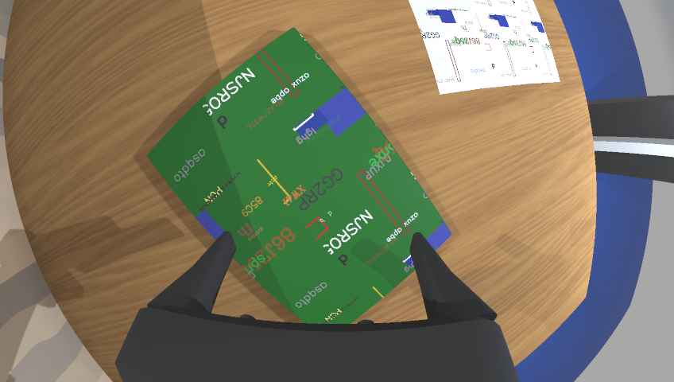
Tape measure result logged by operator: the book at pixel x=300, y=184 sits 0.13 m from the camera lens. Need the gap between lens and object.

From what you told me, 0.13 m.

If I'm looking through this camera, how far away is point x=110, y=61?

The camera is 0.103 m from point x=110, y=61.

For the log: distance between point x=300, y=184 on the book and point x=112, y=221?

It comes to 0.124 m.

